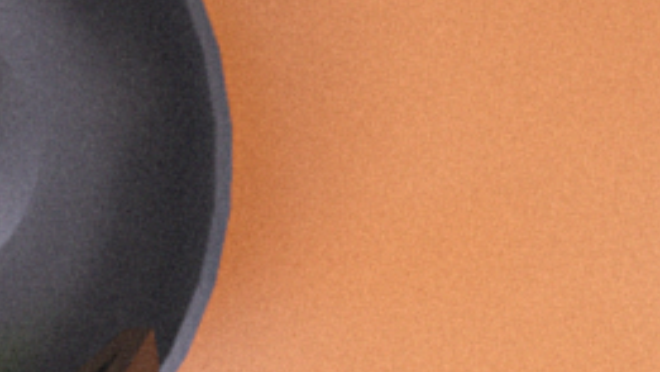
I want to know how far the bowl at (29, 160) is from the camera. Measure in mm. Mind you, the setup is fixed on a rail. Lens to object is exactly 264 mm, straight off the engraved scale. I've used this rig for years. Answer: 264 mm
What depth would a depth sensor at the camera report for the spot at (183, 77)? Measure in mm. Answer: 228 mm
